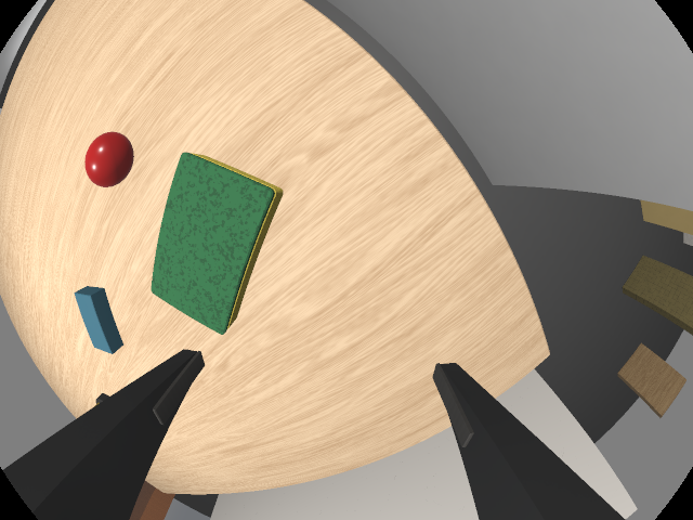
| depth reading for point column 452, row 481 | 29.4 centimeters |
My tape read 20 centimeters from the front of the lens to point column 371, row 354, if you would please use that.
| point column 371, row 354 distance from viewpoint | 20 centimeters |
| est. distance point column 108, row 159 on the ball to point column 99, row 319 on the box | 17.8 centimeters |
